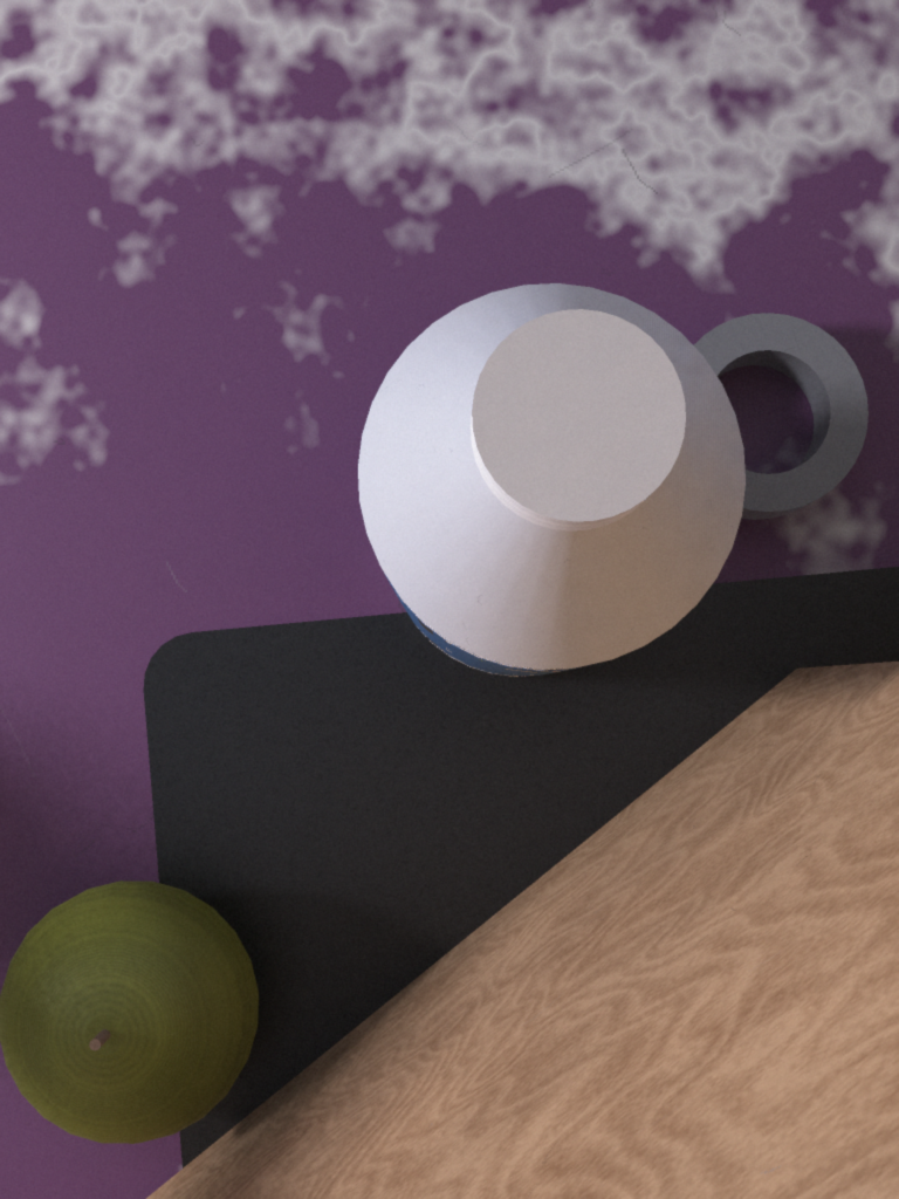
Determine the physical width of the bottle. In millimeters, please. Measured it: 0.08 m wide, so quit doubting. 80 millimeters
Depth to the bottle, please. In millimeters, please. 263 millimeters
